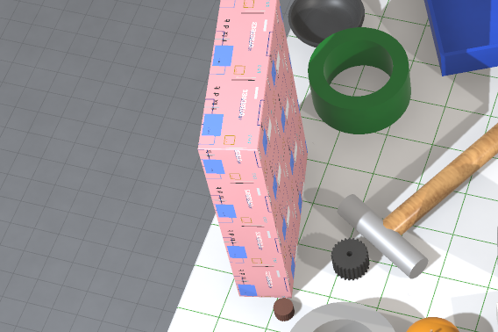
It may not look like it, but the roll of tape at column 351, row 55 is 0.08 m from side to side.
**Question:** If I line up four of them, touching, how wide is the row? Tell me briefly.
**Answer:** Going by the figure you gave, it's 0.32 m.

